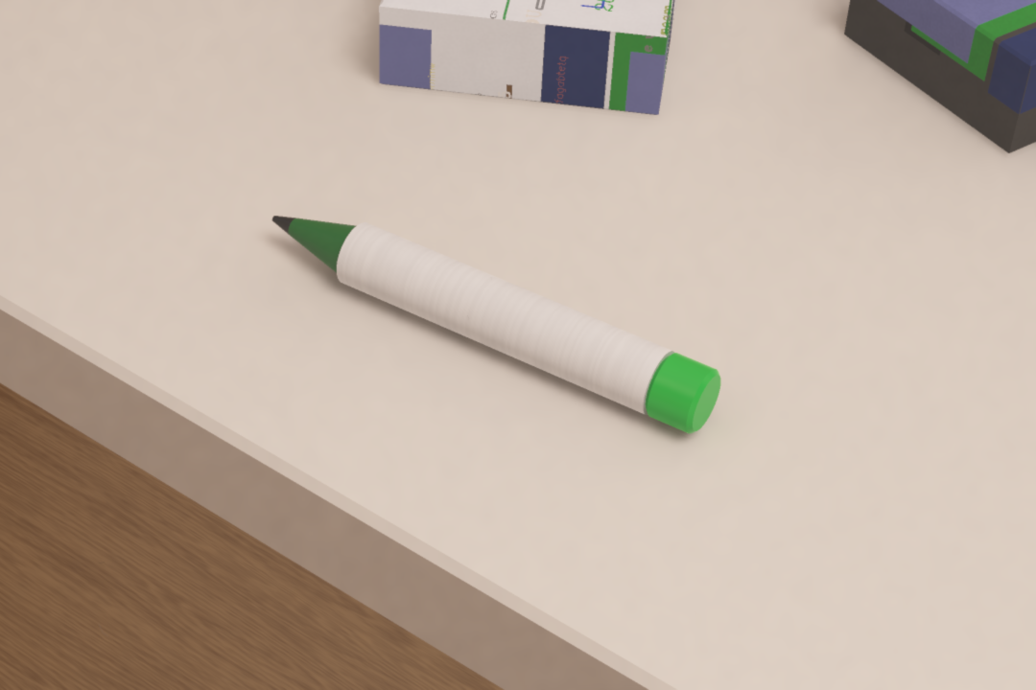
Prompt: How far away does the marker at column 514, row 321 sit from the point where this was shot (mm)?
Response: 471mm

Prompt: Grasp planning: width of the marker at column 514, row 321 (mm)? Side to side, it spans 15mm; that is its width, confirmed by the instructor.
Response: 15mm

